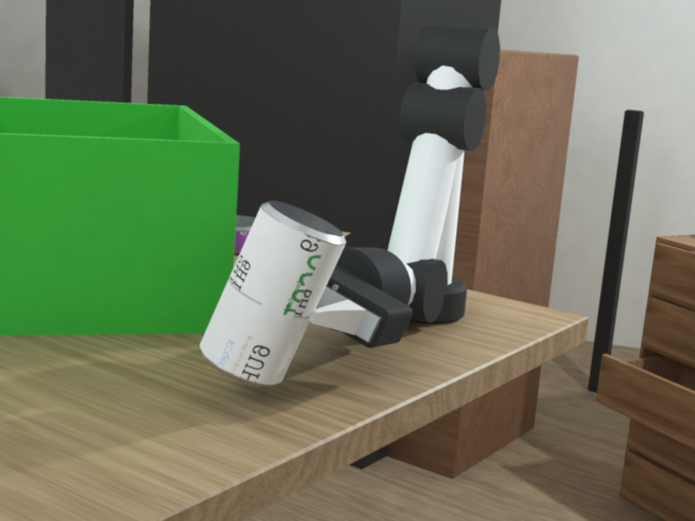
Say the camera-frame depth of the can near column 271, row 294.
698 mm
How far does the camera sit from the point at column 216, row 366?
714 mm
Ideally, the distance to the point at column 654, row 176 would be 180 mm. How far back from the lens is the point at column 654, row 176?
3328 mm
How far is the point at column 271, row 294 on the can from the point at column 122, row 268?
218 mm
